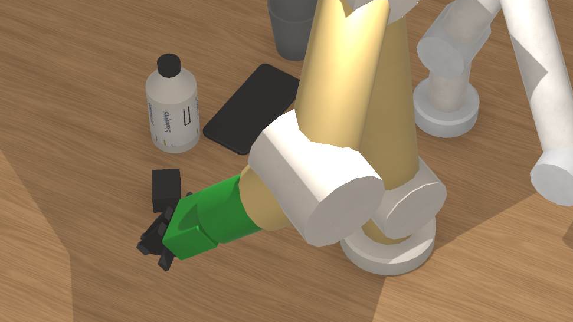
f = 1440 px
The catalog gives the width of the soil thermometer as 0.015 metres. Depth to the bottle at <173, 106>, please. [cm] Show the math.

Physical span ~ 6.4 cm
Edge pixels: (147, 105), (197, 101)
Apparent span = sqrt((197 - 147)**2 + (105 - 101)**2) = 50 px
Depth = focal length * physical span / apparent span = 1440 * 6.4 / 50 = 184.3 cm
